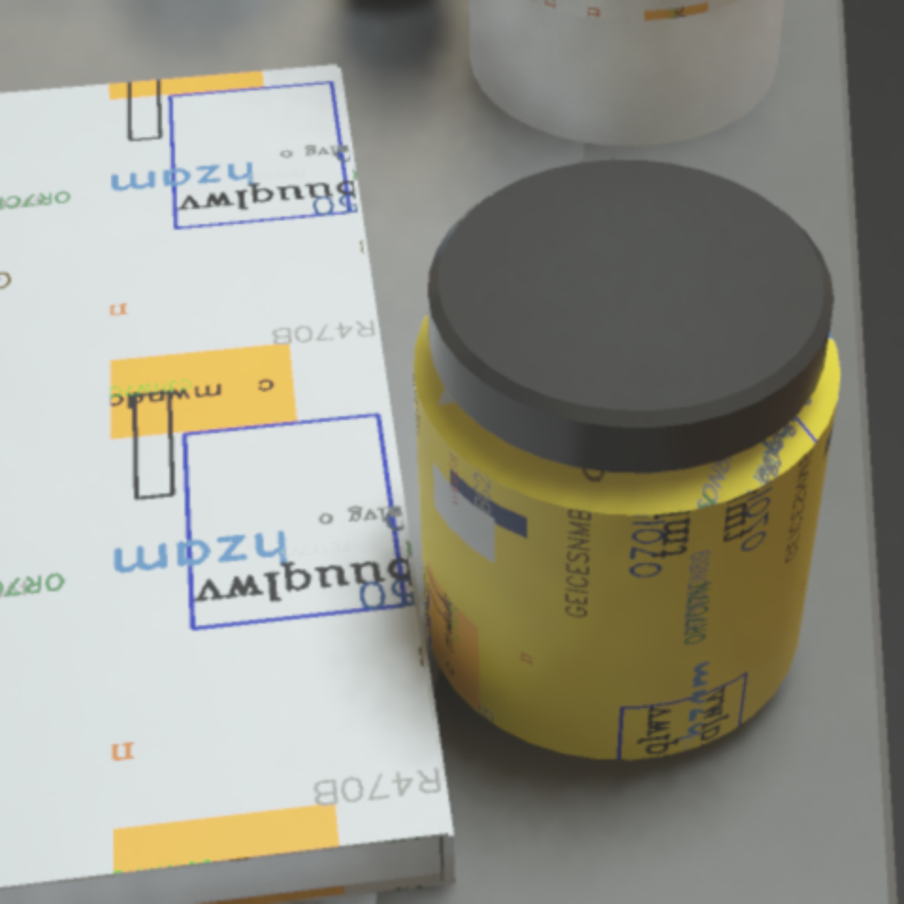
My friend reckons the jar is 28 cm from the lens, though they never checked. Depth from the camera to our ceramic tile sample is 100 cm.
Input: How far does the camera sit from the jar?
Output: 33.6 cm
